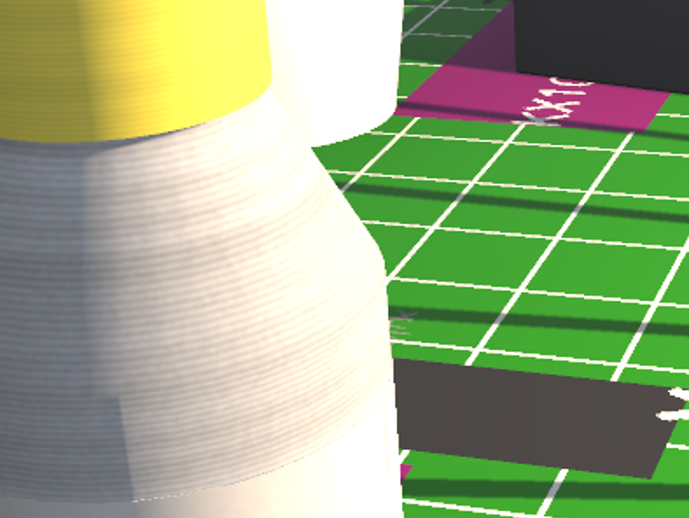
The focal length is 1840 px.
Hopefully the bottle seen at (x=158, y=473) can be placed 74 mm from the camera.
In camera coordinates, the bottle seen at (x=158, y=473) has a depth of 163 mm.
